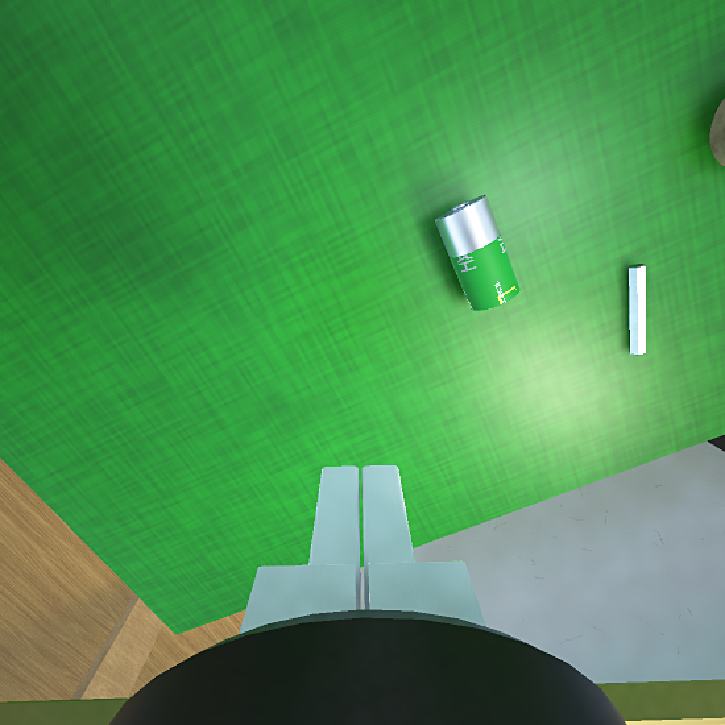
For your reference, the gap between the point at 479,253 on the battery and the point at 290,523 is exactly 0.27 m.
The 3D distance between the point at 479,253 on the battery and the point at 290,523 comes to 0.27 m.
